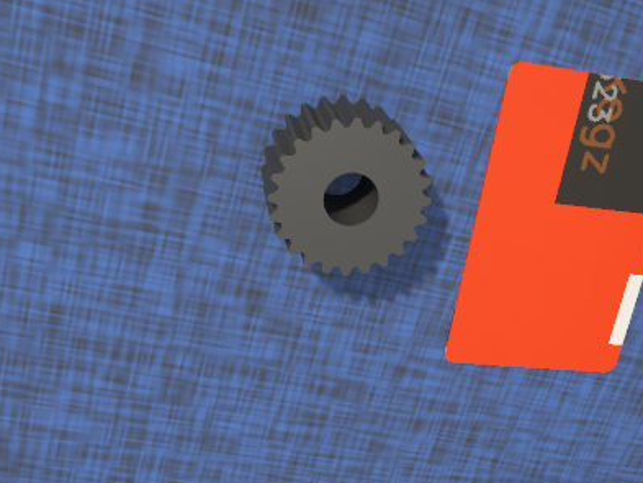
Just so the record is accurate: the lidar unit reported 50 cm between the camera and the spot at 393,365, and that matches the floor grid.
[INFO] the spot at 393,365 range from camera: 50 cm
